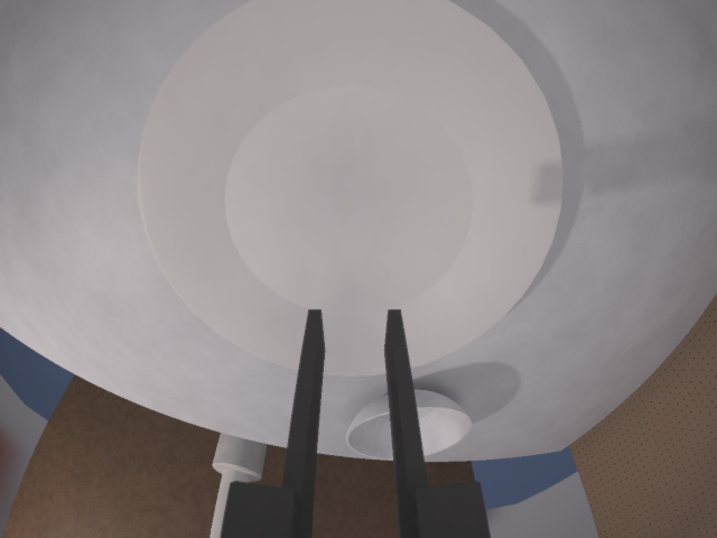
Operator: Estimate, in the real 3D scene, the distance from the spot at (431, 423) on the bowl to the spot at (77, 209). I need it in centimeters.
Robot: 40.7 centimetres
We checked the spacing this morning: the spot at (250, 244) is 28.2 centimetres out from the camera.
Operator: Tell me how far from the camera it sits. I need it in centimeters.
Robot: 28.2 centimetres
